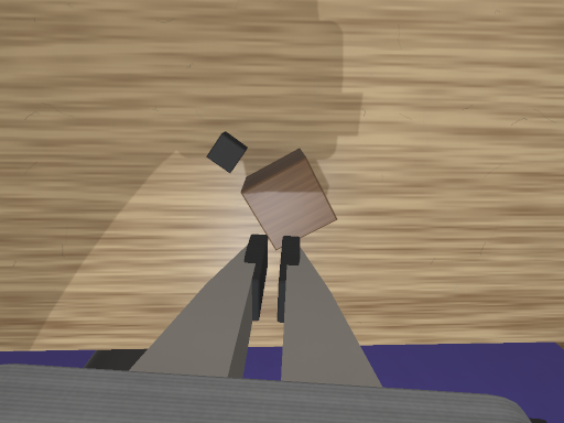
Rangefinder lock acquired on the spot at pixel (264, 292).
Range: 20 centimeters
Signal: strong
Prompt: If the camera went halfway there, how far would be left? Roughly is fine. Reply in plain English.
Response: That comes to 10 centimeters.

